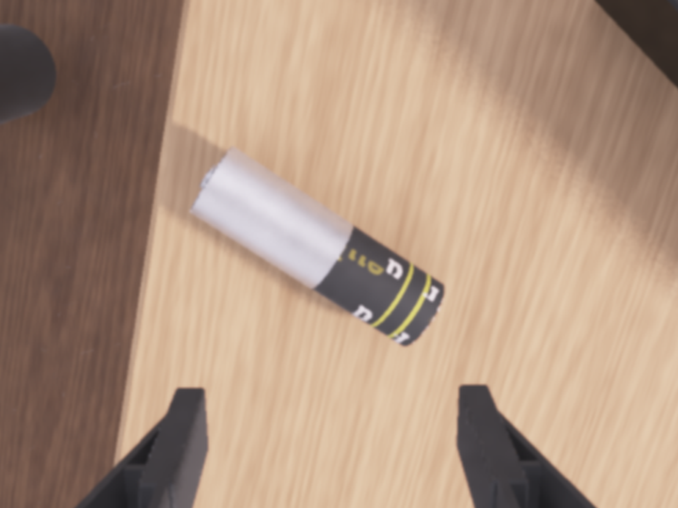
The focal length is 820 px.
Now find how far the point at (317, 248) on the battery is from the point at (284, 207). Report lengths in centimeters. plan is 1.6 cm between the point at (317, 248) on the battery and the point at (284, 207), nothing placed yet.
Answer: 1.4 cm
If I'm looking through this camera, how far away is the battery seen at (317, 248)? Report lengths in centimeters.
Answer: 21.3 cm
